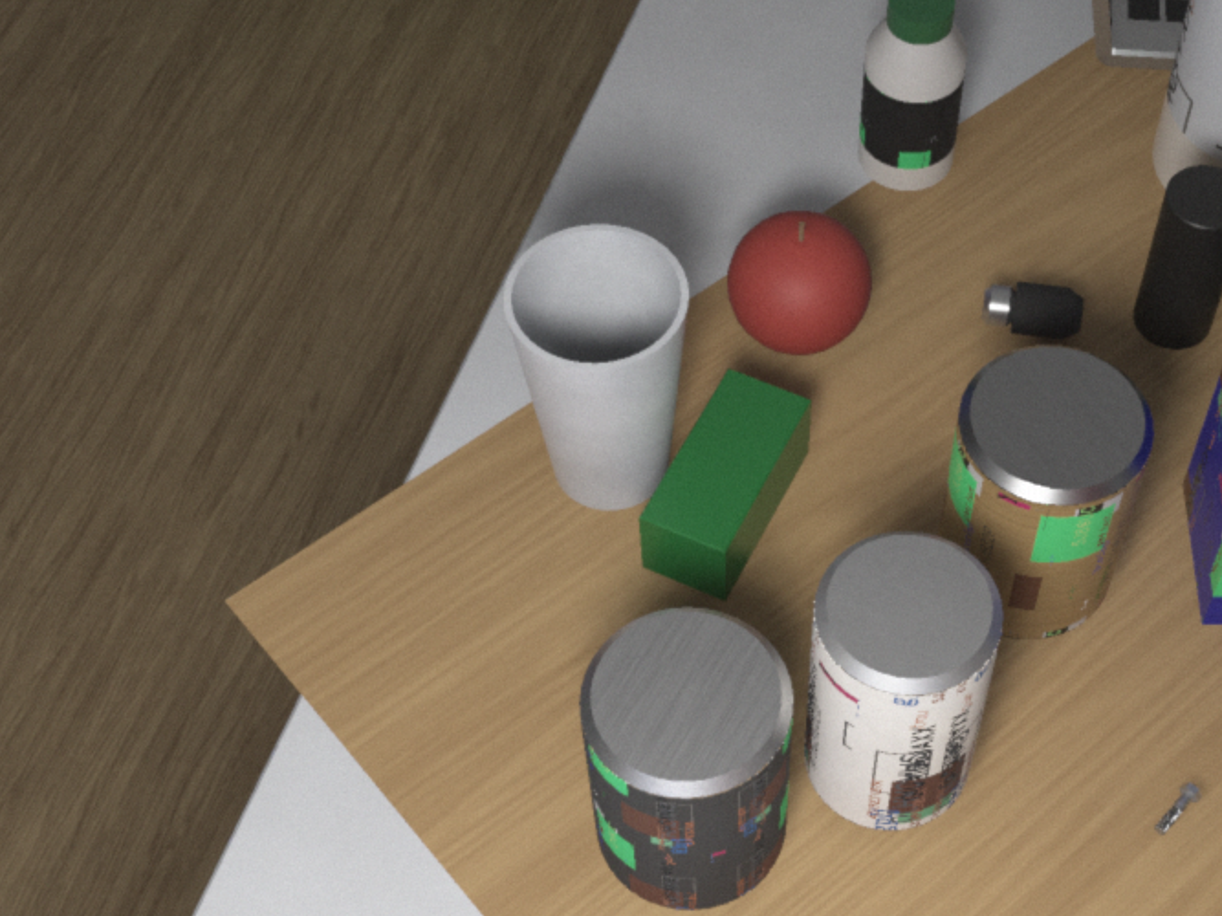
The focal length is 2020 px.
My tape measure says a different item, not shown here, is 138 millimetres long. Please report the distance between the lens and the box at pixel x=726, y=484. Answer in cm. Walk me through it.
Actual size ≈ 9.2 cm
Opposite edges: (671, 578), (777, 387)
Apparent size = √((777 - 671)² + (578 - 387)²) = 218 px
Distance from the camera = focal length × actual size / apparent size = 2020 × 9.2 / 218 = 85.2 cm
